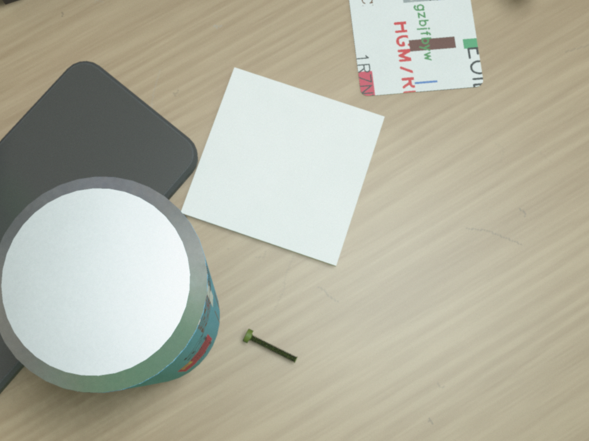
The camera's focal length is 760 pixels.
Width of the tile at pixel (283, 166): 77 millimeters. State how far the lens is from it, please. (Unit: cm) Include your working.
True span ≈ 7.7 cm (your figure)
Opposite edges: (207, 140), (359, 191)
Span in the image = √((359 − 207)² + (191 − 140)²) = 160 px
Depth = focal length × true span / span in the image = 760 × 7.7 / 160 = 36.6 cm
